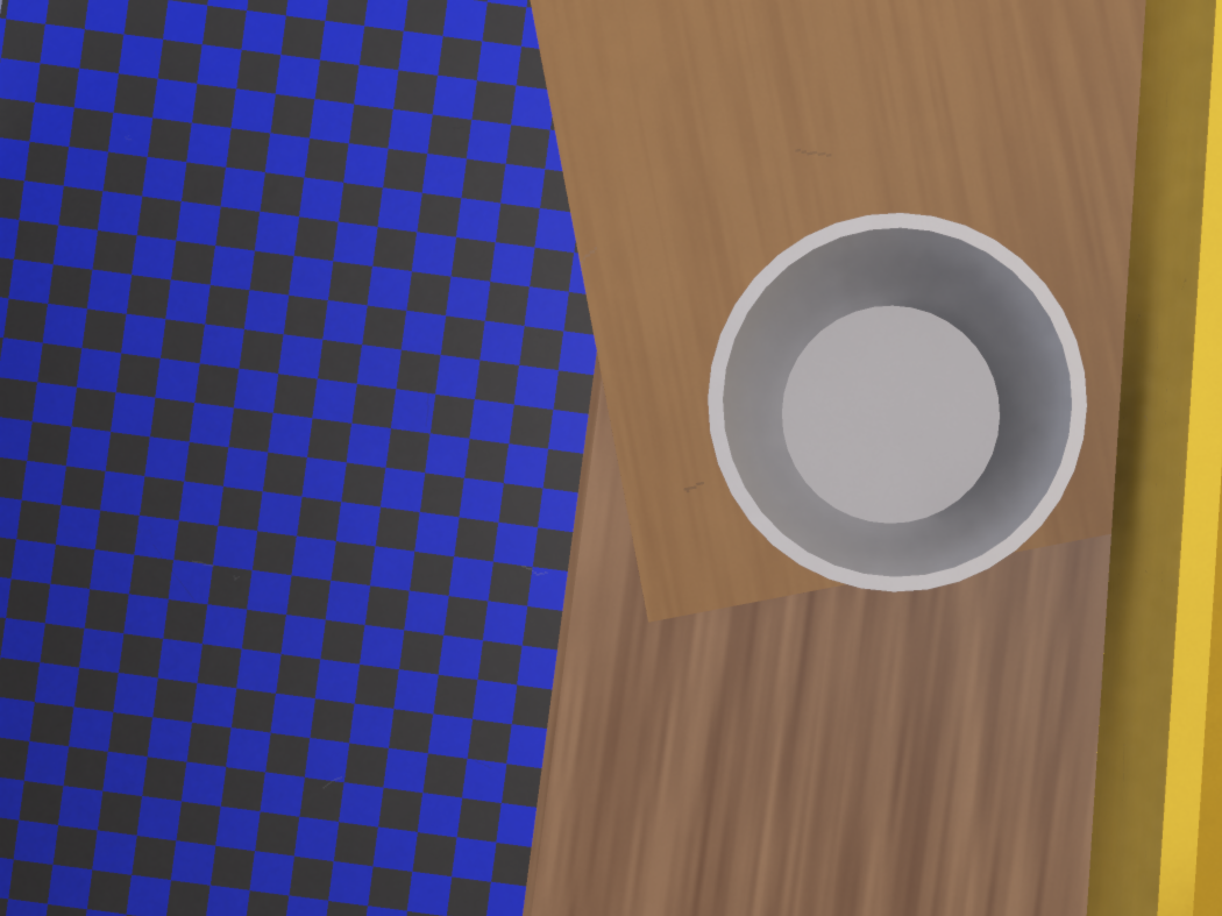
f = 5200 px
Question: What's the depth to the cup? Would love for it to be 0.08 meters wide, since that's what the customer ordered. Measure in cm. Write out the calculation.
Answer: Physical size: about 7.7 cm
Endpoints: (728, 318), (1065, 486)
Size in the image = sqrt((1065 - 728)^2 + (486 - 318)^2) = 377 px
Distance = focal length * physical size / size in the image = 5200 * 7.7 / 377 = 106.2 cm
